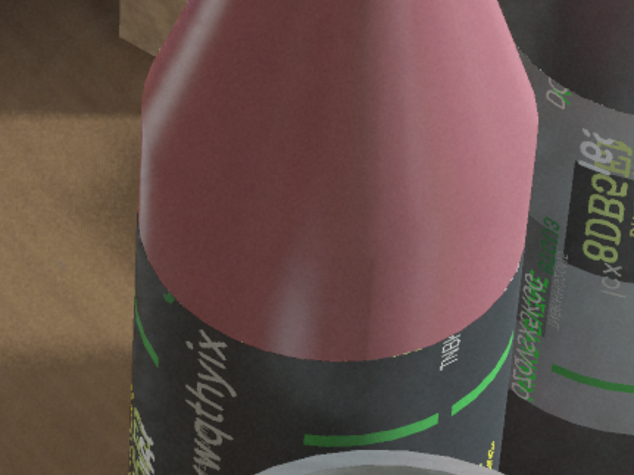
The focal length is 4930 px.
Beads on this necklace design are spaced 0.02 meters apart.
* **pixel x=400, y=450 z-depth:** 0.75 meters
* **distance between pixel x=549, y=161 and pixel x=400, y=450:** 0.07 meters
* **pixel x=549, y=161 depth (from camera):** 0.8 meters
